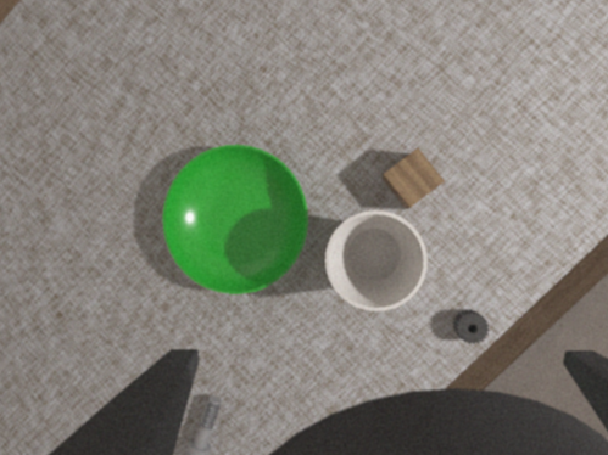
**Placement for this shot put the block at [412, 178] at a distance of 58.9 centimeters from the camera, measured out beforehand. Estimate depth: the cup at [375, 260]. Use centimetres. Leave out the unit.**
64.6

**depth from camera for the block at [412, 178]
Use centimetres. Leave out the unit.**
58.9

